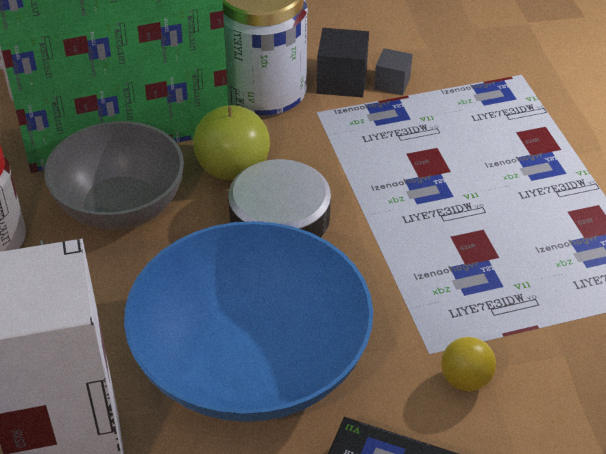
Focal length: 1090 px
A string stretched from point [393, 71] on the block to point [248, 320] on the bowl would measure 31.3 cm.
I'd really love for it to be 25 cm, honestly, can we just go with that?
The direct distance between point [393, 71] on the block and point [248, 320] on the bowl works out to 31.3 cm.
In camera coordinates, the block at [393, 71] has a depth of 102.7 cm.
